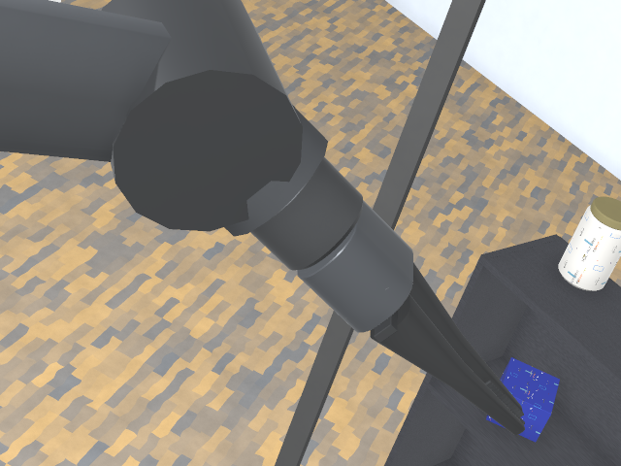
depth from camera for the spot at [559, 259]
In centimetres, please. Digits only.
200.4
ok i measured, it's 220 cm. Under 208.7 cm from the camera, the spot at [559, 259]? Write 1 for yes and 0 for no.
0
